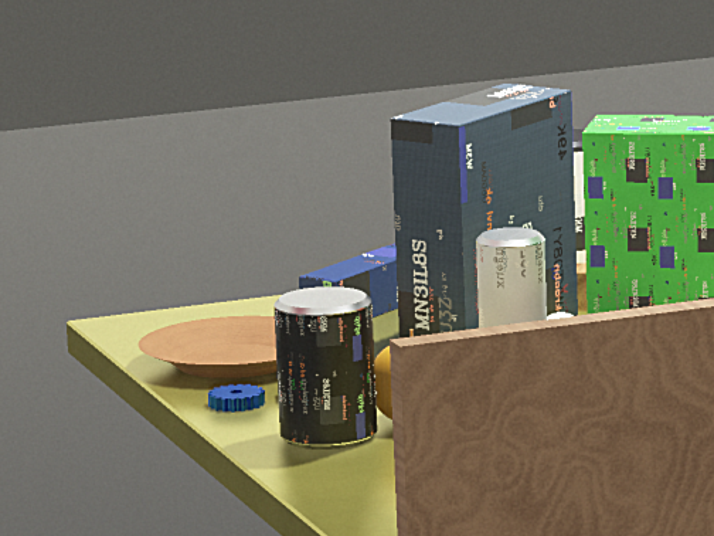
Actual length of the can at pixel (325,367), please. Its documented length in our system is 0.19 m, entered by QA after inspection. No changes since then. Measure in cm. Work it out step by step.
Physical span = 19.0 cm (your figure)
No estimate is needed, so the answer is 19.0 cm.
